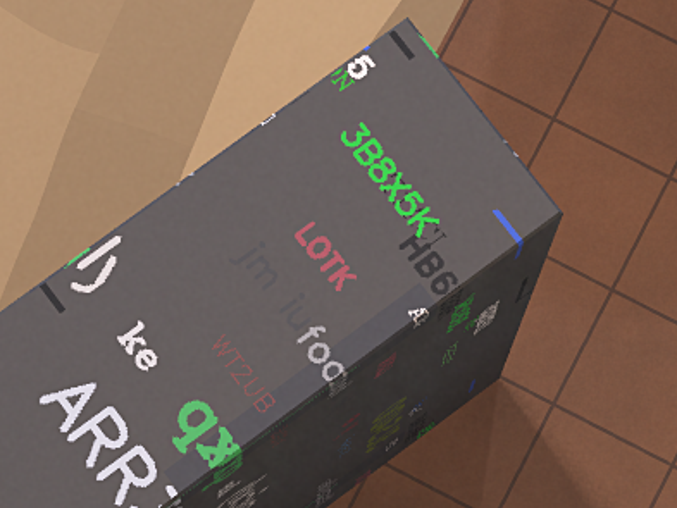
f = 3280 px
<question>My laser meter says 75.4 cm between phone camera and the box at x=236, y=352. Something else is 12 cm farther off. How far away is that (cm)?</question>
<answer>87.4</answer>
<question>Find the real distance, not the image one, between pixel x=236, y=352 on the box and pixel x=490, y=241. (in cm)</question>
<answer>6.4</answer>
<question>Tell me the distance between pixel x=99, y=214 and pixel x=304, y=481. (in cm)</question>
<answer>14.2</answer>
